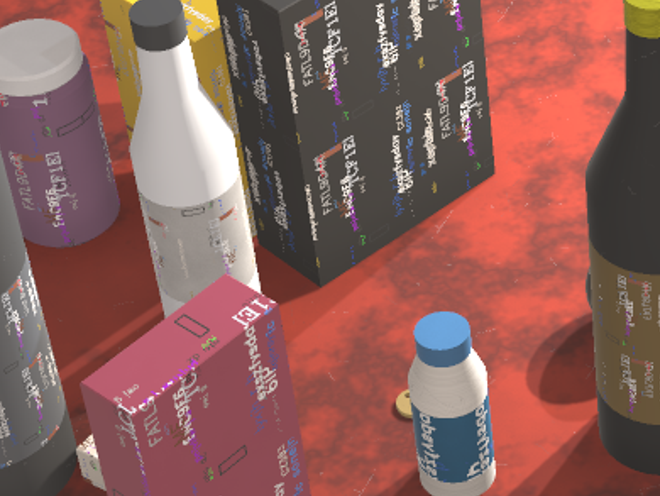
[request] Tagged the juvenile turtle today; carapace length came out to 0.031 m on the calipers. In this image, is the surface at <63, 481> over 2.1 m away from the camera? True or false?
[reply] False.
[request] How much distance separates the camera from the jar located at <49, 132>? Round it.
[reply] 1.5 m or so.
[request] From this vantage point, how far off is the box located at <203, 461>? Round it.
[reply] It's about 1.2 m away.
